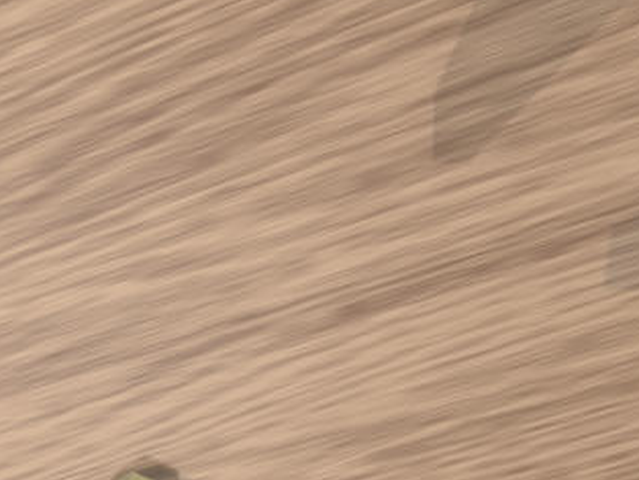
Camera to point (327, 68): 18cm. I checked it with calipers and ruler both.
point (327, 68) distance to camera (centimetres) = 18
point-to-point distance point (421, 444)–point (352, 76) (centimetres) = 10
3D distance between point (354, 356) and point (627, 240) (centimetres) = 7
